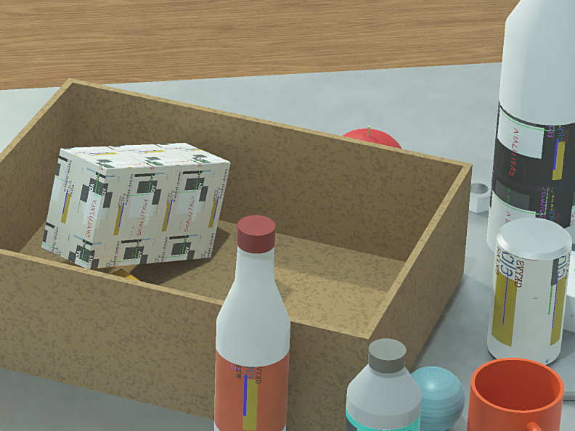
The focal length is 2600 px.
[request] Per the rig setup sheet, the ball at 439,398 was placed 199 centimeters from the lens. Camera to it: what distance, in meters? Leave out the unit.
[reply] 1.99
